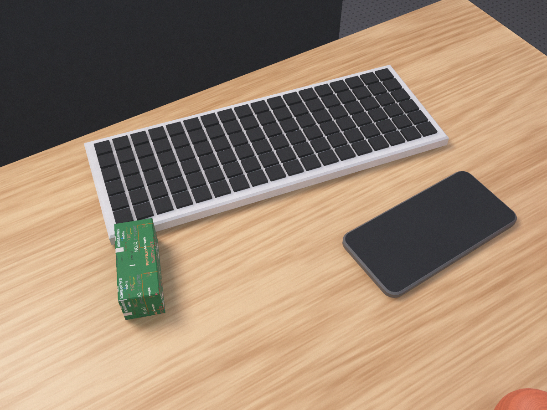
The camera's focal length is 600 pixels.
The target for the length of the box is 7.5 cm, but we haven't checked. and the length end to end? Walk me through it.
Depth ≈ 51.4 cm
Endpoints: (132, 221), (142, 316)
Size in pixels = sqrt((142 - 132)^2 + (316 - 221)^2) = 96 px
Actual size = depth * size in pixels / focal length = 51.4 * 96 / 600 = 8.2 cm
